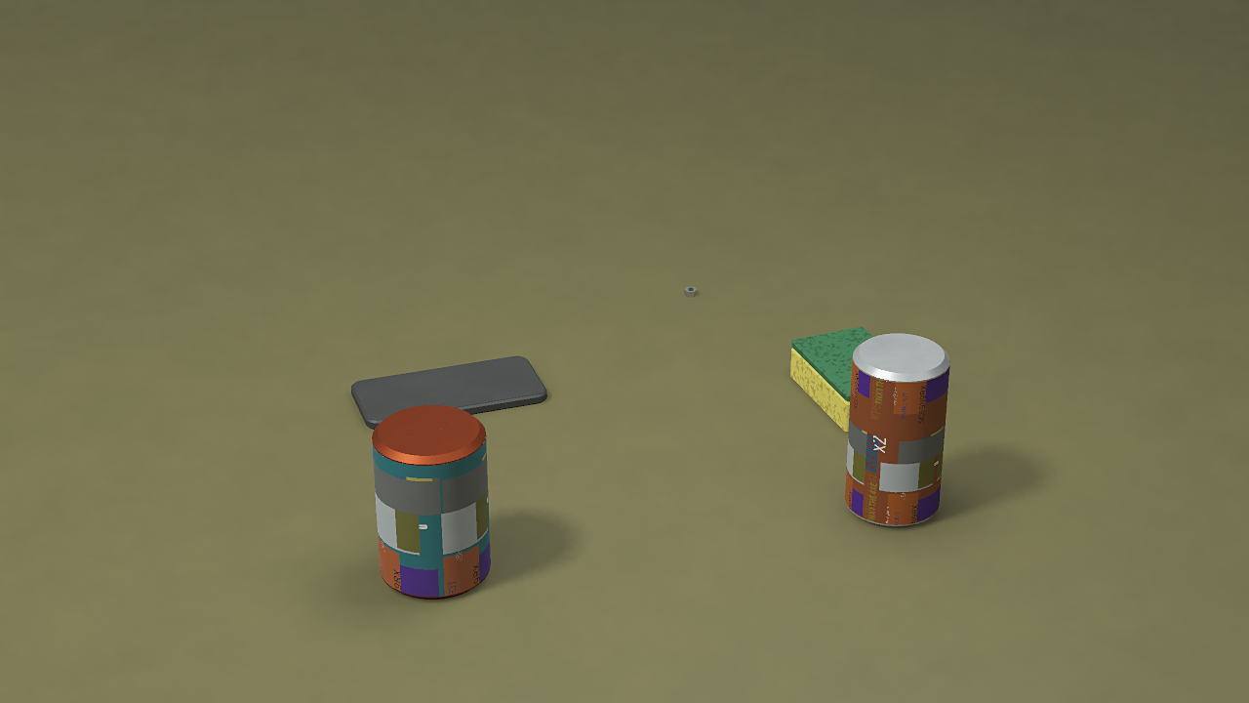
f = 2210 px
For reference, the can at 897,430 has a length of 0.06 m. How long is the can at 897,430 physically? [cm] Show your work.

Actual size = 6.0 cm (from the question)
There's nothing to calculate: the length is 6.0 cm.
